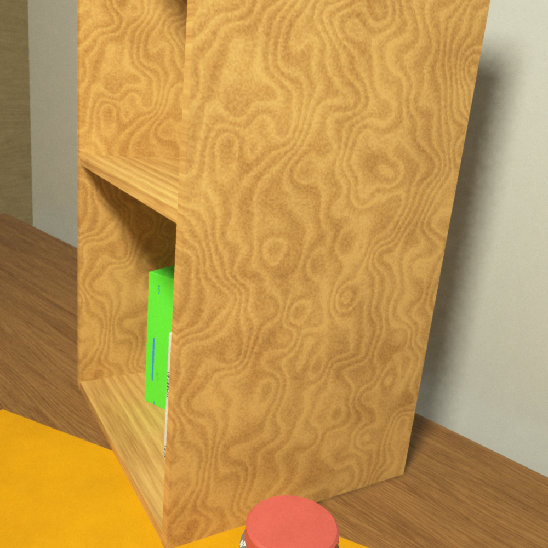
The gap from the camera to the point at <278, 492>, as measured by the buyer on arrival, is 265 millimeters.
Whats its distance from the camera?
265 millimeters.
